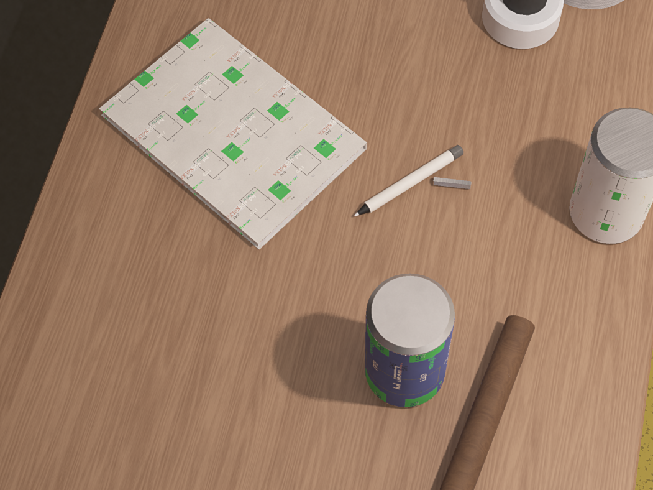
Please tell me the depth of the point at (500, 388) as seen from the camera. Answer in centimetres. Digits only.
100.1
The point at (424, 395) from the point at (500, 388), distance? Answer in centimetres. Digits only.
6.1
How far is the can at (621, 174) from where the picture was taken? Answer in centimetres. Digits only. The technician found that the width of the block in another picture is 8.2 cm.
98
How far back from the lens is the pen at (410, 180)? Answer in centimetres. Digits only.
110.6
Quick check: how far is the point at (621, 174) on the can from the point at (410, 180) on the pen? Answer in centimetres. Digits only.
20.1
